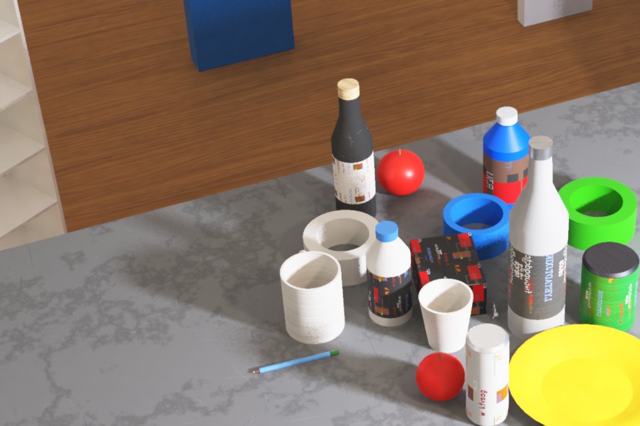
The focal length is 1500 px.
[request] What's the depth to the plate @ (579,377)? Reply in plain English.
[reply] The scene depth at the plate @ (579,377) is 1.95 m.
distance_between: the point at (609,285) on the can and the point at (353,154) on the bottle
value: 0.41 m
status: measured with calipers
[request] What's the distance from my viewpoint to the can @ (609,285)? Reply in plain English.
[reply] Along the camera's viewing axis, the can @ (609,285) is 1.88 m out.
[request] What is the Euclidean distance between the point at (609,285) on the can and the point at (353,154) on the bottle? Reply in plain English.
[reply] Going straight from the point at (609,285) on the can to the point at (353,154) on the bottle covers 0.41 m.
